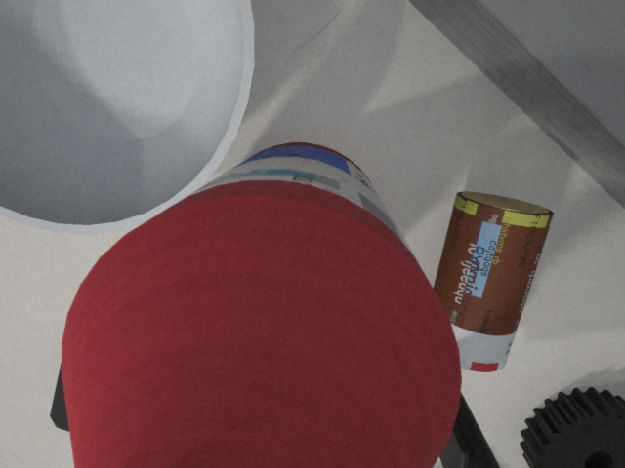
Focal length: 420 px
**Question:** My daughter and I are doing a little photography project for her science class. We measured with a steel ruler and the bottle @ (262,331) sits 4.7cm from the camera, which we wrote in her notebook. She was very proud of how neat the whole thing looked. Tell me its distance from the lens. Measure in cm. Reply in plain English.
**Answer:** I'll go with the given 4.7cm.

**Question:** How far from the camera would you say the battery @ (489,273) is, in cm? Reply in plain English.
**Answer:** 13.6cm from the camera.

